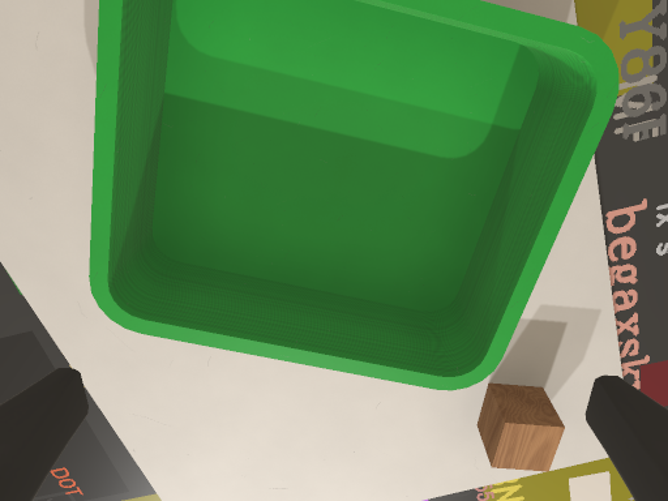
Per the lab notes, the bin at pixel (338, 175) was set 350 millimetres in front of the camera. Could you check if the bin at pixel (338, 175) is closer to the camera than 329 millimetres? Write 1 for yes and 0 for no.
0
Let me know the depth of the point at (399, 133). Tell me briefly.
The point at (399, 133) has a depth from the camera of 338 millimetres.
